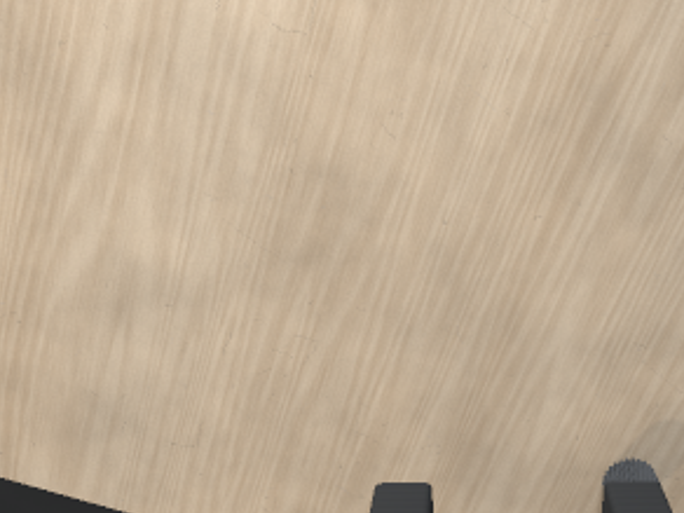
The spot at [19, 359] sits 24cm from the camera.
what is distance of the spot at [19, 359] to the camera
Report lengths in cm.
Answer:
24 centimeters
